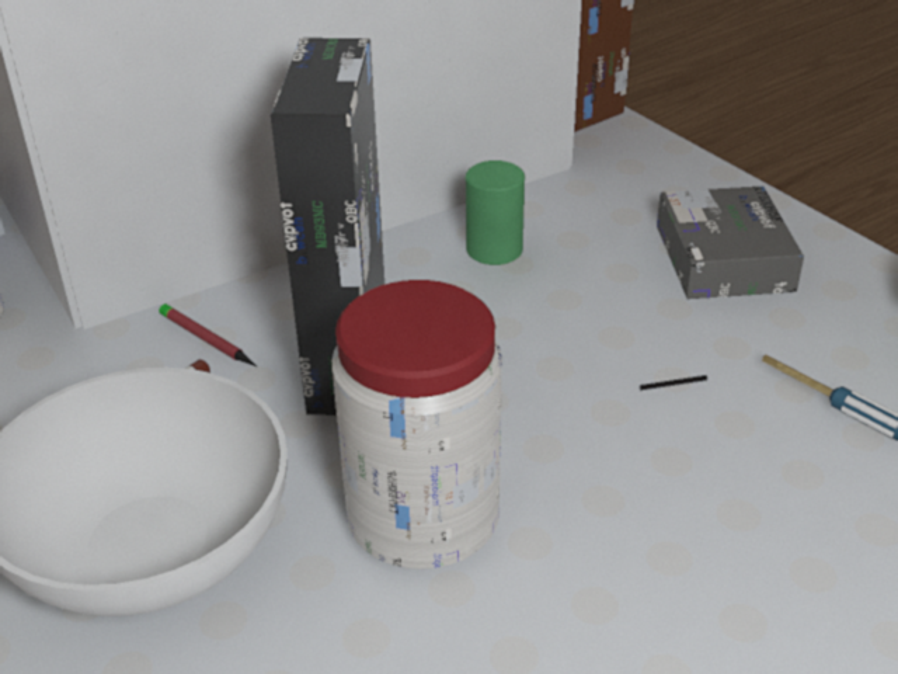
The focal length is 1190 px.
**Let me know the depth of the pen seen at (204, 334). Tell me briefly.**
Roughly 0.712 m from the viewpoint.

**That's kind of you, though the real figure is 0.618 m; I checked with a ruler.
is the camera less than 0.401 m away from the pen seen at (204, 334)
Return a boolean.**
False

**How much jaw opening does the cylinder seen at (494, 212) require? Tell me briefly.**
0.032 m wide.

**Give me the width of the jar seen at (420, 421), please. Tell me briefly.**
0.063 m

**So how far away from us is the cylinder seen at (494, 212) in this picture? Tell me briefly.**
The camera is 0.651 m from the cylinder seen at (494, 212).

